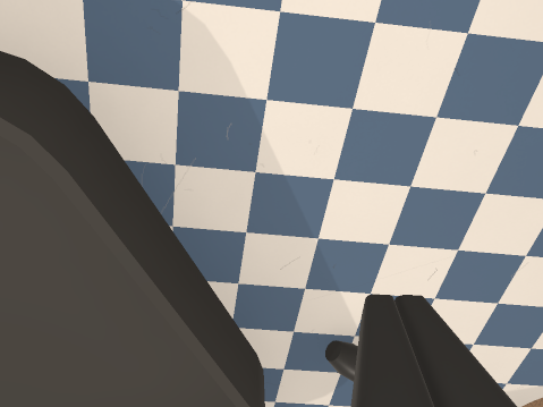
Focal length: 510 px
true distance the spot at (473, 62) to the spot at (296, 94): 4cm
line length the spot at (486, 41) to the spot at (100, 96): 9cm
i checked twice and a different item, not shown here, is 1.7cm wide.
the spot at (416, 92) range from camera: 13cm
